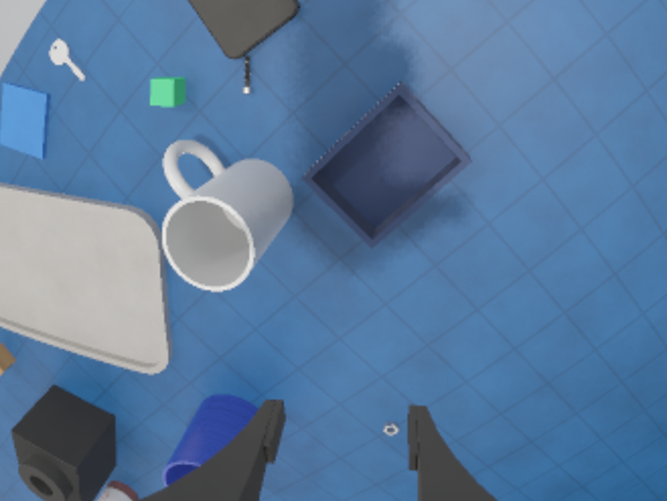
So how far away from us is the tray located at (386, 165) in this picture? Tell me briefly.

Around 38 centimetres.

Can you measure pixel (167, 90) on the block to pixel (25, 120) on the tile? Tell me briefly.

Approximately 18 centimetres.

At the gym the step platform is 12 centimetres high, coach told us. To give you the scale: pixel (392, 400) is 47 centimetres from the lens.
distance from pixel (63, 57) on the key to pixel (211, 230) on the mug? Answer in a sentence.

I get 21 centimetres.

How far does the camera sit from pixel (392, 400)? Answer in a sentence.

It's 47 centimetres away.

